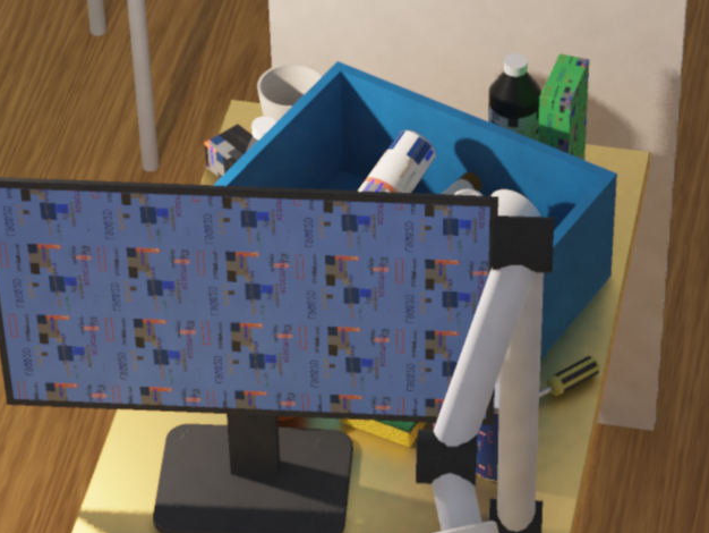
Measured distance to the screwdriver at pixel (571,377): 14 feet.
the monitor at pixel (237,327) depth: 12.9 feet
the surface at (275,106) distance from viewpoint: 14.9 feet
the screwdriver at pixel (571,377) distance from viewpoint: 14 feet
